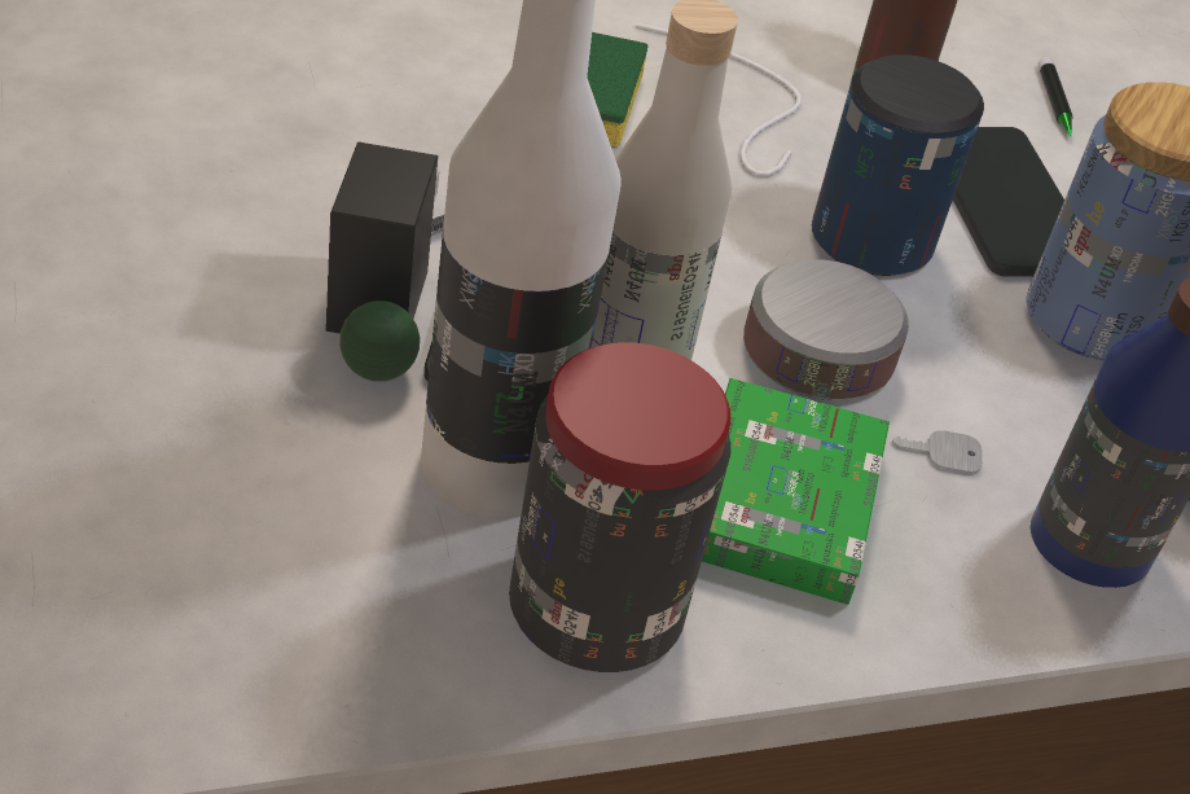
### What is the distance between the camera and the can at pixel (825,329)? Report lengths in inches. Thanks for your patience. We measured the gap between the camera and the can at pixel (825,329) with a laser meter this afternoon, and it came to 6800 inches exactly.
I think there's been a mix-up: it looks like 36.7 inches, not 6800 inches.

